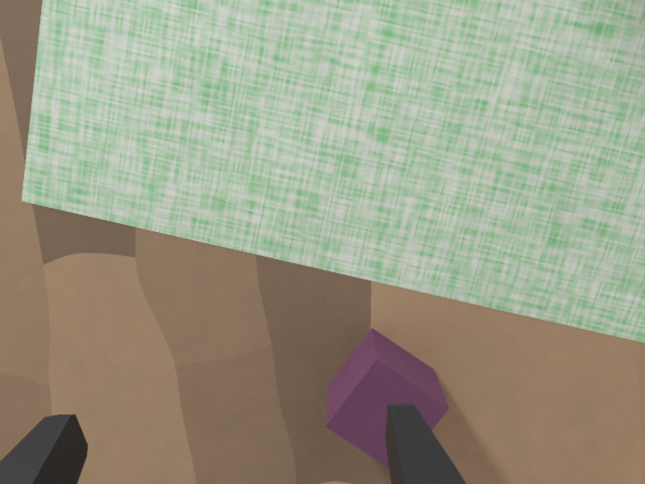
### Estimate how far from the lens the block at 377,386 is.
194 millimeters

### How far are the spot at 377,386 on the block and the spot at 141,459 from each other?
128 millimeters

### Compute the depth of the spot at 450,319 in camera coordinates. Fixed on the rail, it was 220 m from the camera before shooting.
220 m can't be right. It looks like about 224 millimeters.

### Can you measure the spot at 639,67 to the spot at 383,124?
102 millimeters

